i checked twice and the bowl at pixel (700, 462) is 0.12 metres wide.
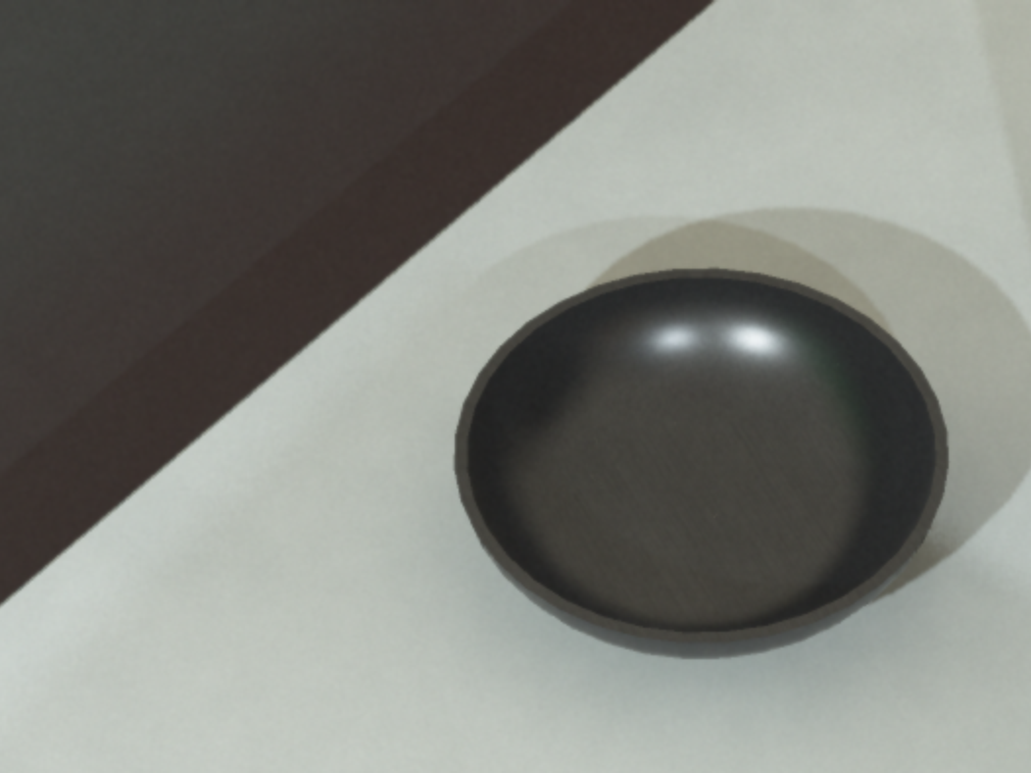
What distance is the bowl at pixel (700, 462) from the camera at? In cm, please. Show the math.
Actual span ≈ 12.0 cm (from the question)
Edge pixels: (455, 463), (947, 463)
Apparent span = 947 − 455 = 492 px
Focal length ≈ 5090 px
Distance = focal length × actual span / apparent span = 5090 × 12.0 / 492 = 124.1 cm
